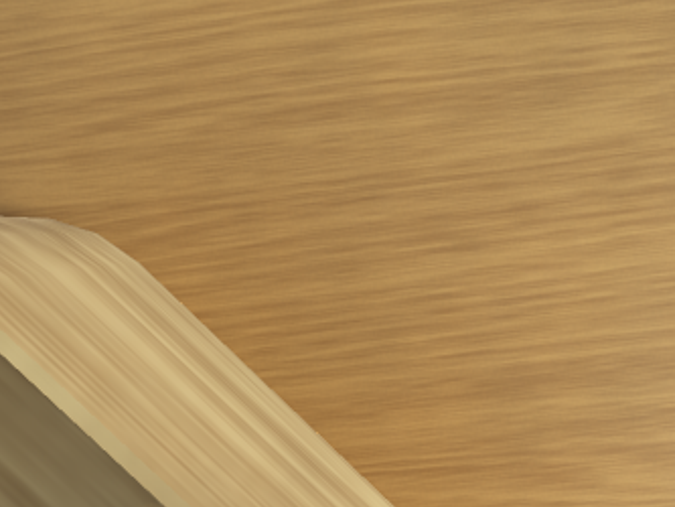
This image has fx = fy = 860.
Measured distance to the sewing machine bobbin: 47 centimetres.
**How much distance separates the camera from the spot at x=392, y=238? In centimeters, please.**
The camera is 18.2 centimeters from the spot at x=392, y=238.

